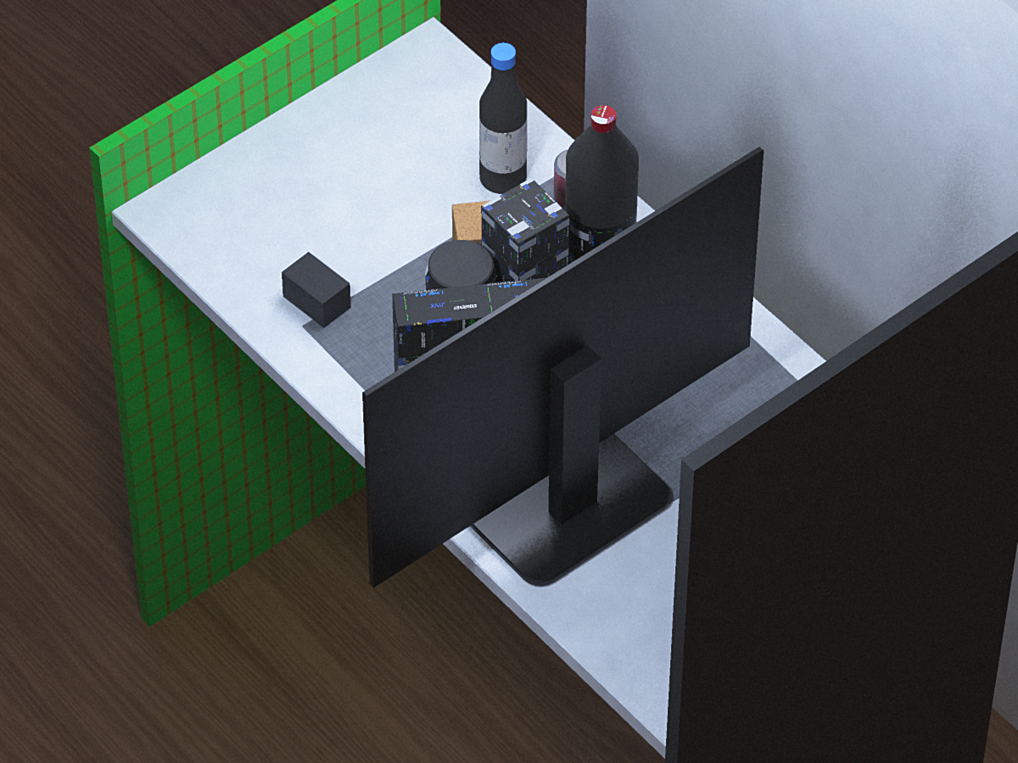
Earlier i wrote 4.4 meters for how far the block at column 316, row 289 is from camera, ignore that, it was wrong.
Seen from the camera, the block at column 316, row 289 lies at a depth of 5.3 meters.
